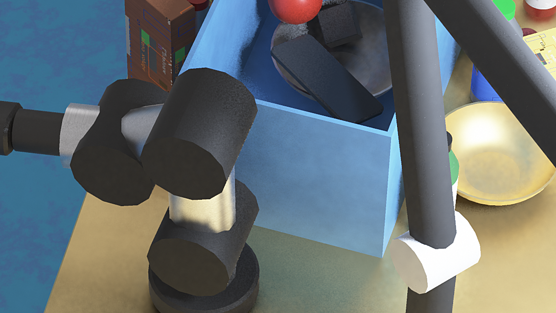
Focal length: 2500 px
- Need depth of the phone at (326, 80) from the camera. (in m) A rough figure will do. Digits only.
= 3.1
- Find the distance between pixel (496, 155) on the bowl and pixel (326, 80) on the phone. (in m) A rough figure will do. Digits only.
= 0.2
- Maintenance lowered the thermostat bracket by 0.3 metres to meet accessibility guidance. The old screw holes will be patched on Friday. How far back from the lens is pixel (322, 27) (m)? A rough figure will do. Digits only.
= 3.2
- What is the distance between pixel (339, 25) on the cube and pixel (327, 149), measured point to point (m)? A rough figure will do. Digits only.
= 0.3
